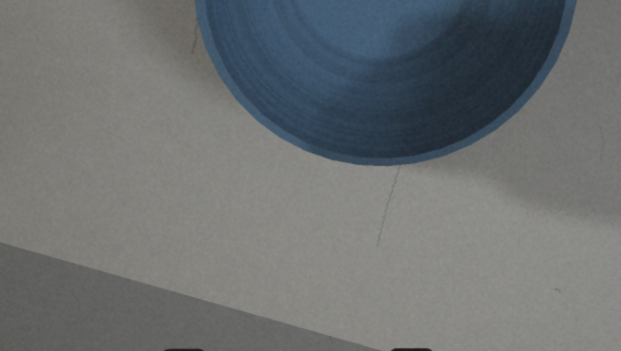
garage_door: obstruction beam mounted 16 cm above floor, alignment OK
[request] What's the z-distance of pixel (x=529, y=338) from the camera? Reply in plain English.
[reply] The z-distance from the camera to pixel (x=529, y=338) is 28.9 cm.
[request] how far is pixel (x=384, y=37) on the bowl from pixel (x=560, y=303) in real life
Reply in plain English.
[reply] Pixel (x=384, y=37) on the bowl and pixel (x=560, y=303) are 15.4 cm apart.
